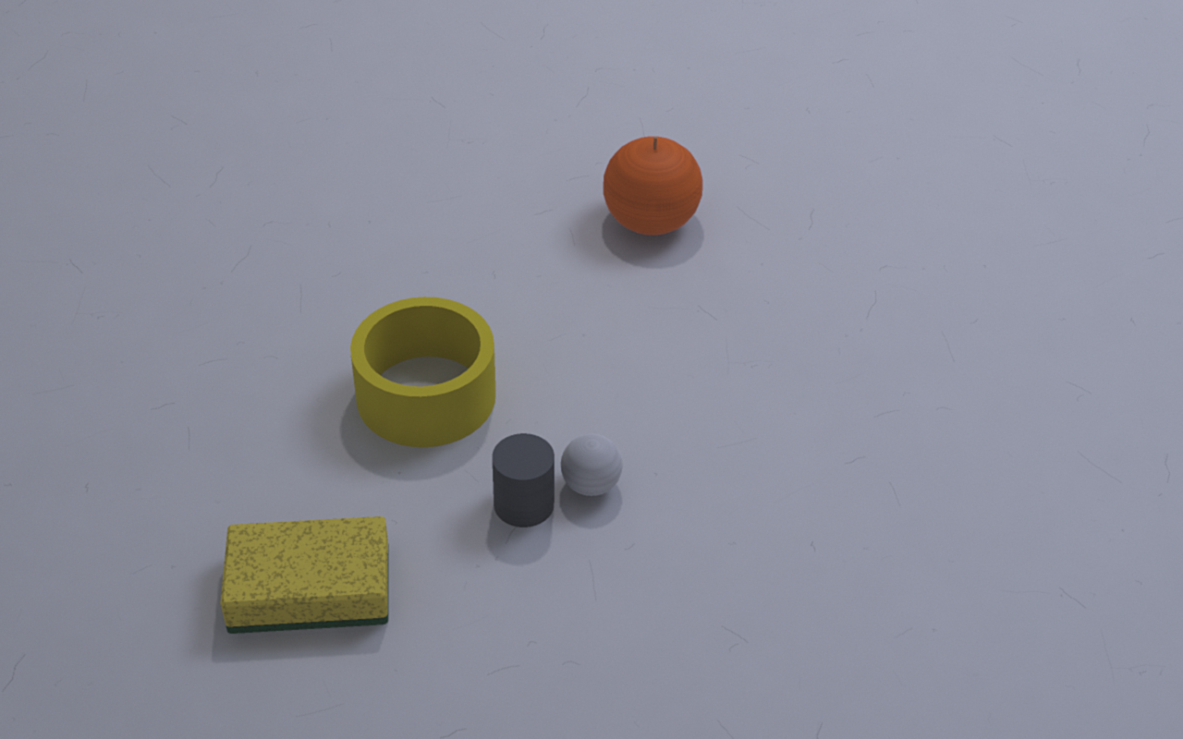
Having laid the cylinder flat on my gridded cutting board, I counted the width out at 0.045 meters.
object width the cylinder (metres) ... 0.045
